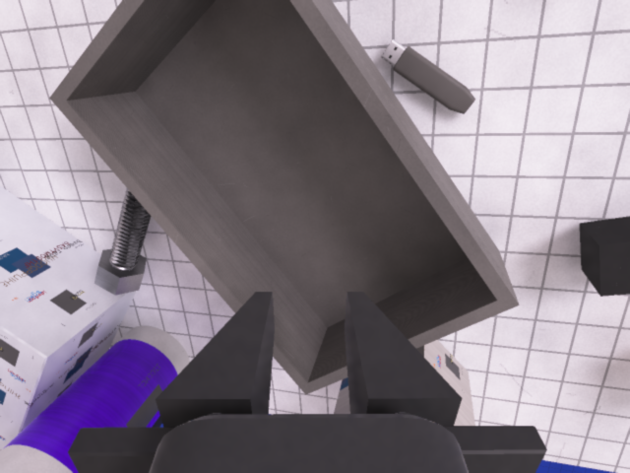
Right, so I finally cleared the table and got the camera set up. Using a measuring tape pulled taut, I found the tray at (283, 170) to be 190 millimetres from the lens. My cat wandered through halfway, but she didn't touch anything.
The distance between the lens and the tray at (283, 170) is 190 millimetres.
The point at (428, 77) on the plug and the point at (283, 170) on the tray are 75 millimetres apart.
